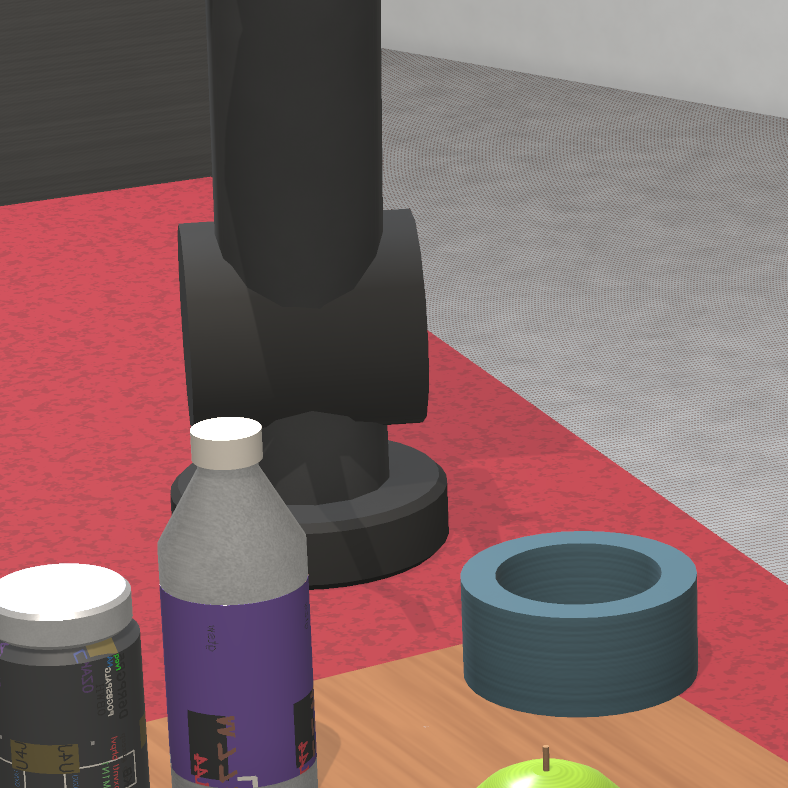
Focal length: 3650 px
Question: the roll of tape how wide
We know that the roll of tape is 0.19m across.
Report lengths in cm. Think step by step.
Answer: Physical size = 19.0 cm (from the question)
No estimate is needed, so the answer is 19.0 cm.
